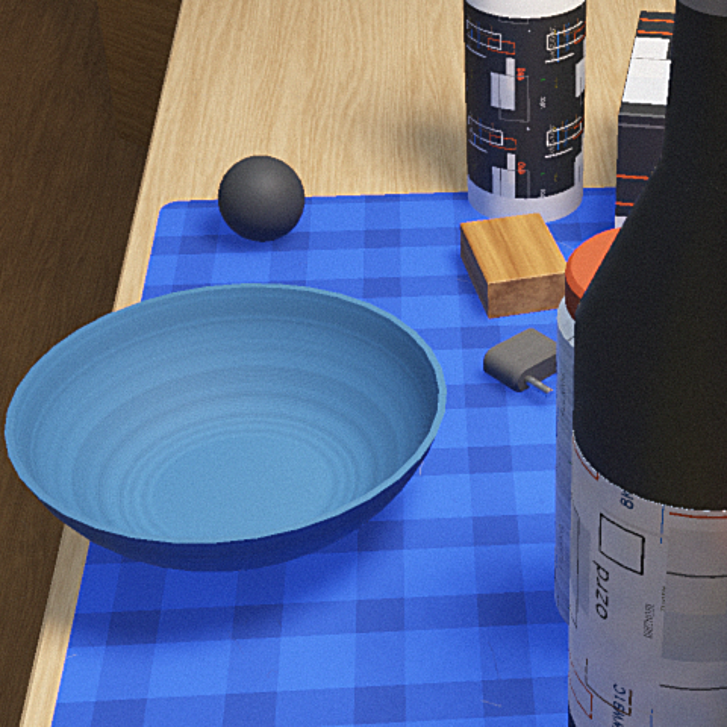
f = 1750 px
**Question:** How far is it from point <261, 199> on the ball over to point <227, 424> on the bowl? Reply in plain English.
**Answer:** Going straight from point <261, 199> on the ball to point <227, 424> on the bowl covers 148 millimetres.

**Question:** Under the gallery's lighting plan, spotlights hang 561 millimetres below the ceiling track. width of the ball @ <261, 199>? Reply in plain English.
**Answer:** Edge to edge, the ball @ <261, 199> spans 41 millimetres.

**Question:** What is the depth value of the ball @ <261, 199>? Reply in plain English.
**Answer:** The range from the camera to the ball @ <261, 199> is 846 millimetres.

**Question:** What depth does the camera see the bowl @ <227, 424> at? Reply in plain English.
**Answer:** Seen from the camera, the bowl @ <227, 424> lies at a depth of 743 millimetres.

